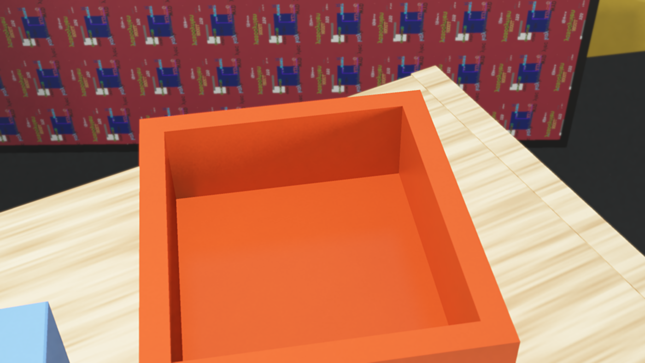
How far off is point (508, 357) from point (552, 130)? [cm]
70.4 cm
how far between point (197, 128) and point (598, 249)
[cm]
12 cm
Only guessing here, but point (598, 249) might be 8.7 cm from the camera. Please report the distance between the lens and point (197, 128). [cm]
24.8 cm
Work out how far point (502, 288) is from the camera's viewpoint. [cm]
24 cm
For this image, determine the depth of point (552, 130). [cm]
86.7 cm
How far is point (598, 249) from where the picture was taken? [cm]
25 cm
